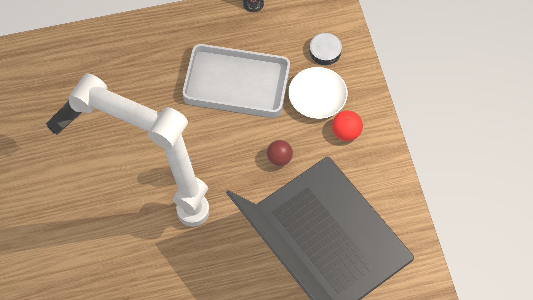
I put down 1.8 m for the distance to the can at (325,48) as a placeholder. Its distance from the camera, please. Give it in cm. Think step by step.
True size ~ 8.4 cm
Opposite edges: (309, 49), (341, 49)
Apparent size = 341 - 309 = 32 px
Focal length ~ 1030 px
Depth = focal length * true size / apparent size = 1030 * 8.4 / 32 = 270.4 cm
